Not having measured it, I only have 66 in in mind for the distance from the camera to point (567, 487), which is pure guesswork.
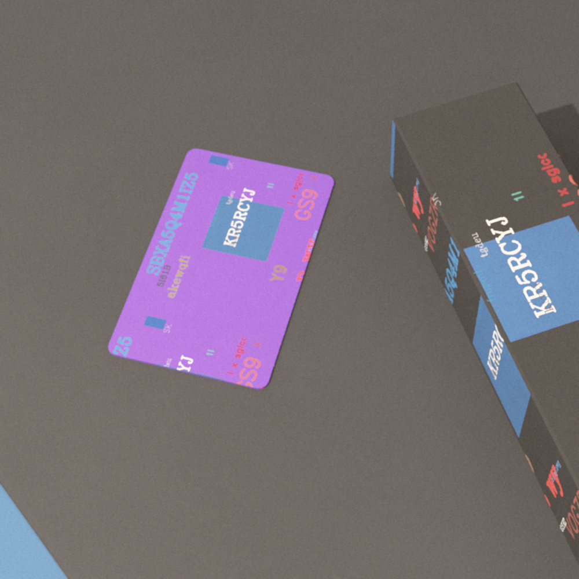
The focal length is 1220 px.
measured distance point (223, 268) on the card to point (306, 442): 2.7 in
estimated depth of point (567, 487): 13.3 in
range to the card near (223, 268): 16 in
